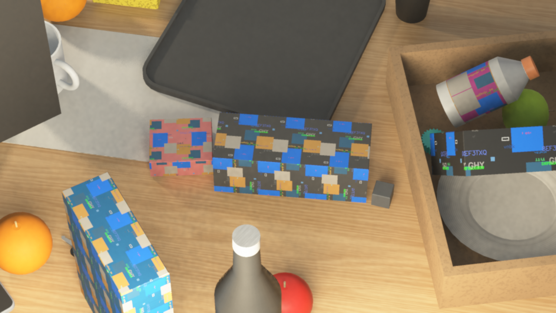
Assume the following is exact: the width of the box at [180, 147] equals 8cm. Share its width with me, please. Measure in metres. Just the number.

0.08

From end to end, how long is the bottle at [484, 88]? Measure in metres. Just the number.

0.13

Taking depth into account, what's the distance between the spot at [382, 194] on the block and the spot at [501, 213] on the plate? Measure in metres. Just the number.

0.15

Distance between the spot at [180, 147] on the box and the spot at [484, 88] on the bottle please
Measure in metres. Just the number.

0.39

